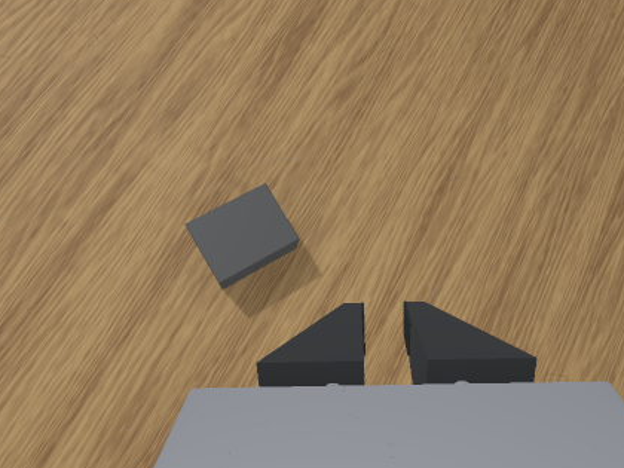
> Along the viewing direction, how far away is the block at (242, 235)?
0.268 m
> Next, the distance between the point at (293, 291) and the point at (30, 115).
0.183 m
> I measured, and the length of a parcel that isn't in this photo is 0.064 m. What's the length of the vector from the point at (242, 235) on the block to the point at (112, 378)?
0.103 m
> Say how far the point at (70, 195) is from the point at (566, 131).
0.323 m
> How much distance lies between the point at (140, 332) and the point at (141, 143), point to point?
0.111 m
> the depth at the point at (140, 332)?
0.276 m
